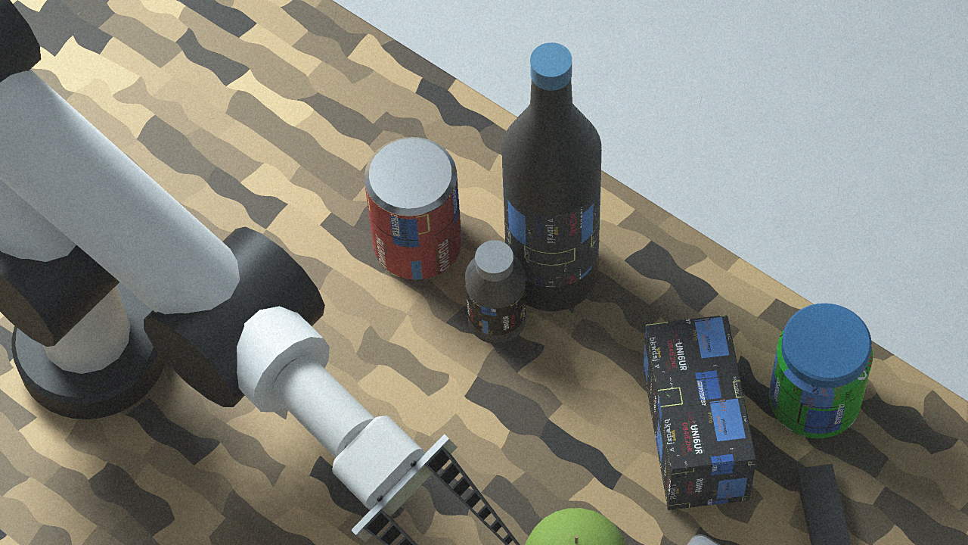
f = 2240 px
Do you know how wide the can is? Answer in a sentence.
I'd say 0.07 meters.
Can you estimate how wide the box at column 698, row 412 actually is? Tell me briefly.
0.08 meters or so.
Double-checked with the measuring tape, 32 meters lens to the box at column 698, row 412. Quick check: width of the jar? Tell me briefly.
Something like 0.07 meters.
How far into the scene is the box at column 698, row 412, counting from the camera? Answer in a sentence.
Roughly 1.71 meters. The 32 meters figure must have the wrong number or unit.
